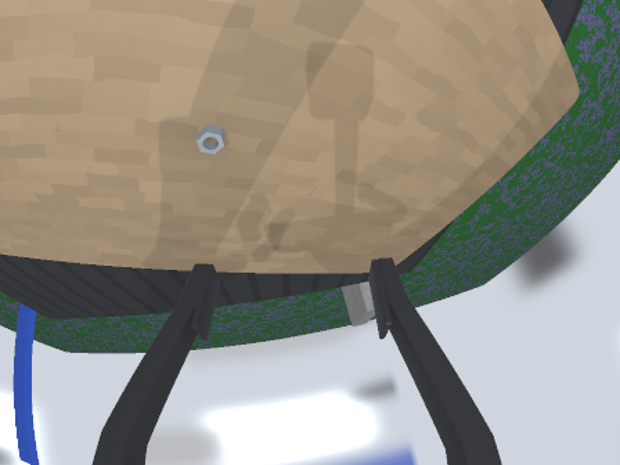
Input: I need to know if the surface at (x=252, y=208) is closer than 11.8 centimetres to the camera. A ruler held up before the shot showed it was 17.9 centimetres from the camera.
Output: no
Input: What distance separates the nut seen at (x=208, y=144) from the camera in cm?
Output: 12.4
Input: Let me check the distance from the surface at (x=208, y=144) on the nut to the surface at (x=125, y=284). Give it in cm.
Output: 20.2
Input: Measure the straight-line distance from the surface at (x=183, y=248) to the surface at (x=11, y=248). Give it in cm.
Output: 17.8
